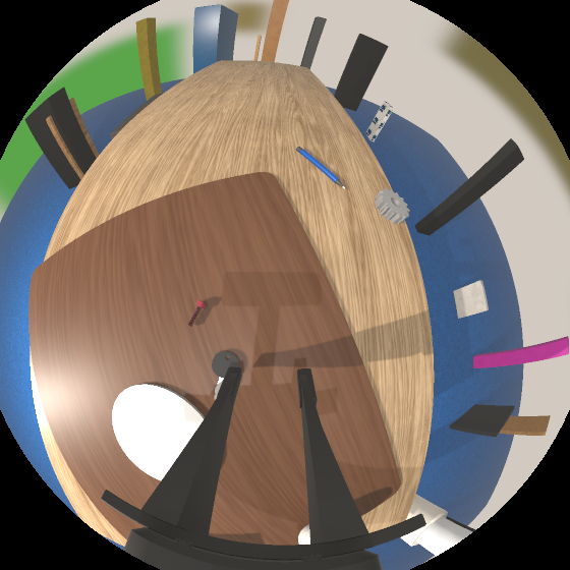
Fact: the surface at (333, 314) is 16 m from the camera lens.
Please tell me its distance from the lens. About 15.8cm, going by the photo. Is 16 m a typo?
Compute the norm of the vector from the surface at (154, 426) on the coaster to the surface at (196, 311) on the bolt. 10.5cm.
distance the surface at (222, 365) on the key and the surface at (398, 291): 18.3cm.
